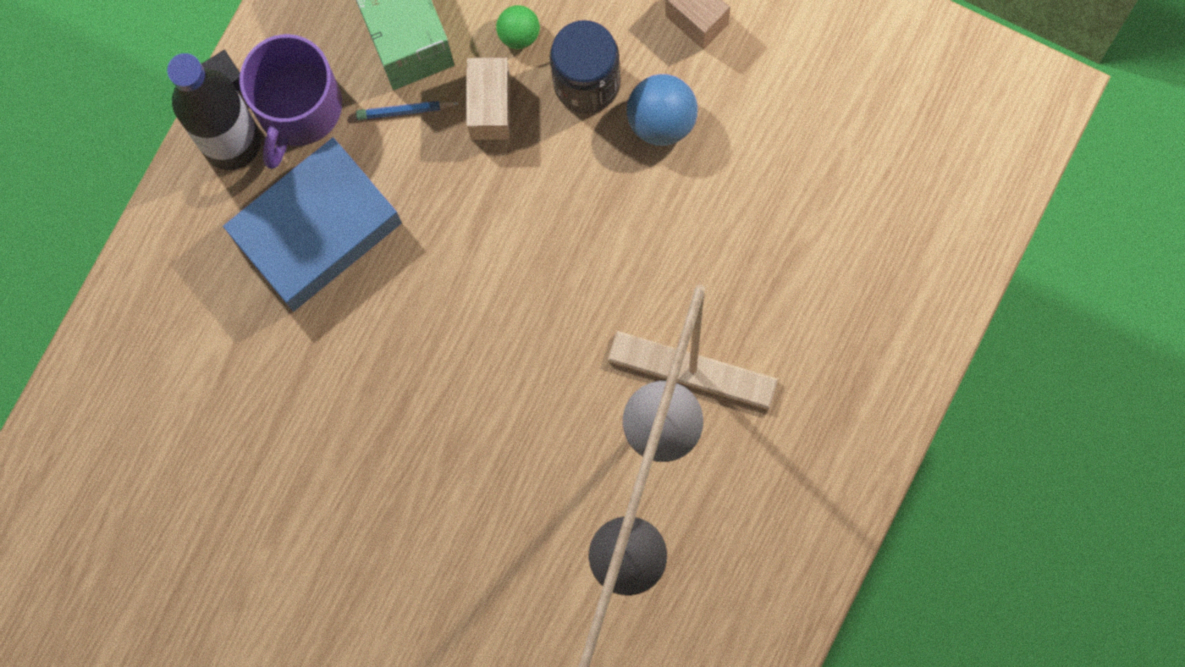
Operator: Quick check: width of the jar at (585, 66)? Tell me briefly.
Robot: It measures about 0.06 m.
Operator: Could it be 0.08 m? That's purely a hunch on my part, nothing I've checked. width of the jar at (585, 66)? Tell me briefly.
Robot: roughly 0.06 m
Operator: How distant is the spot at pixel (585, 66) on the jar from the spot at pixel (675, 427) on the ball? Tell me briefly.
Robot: Close to 0.44 m.
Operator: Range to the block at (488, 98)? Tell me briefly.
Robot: Estimated at 2.25 m.
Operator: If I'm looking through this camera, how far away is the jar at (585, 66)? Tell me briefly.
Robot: Depth: 2.2 m.
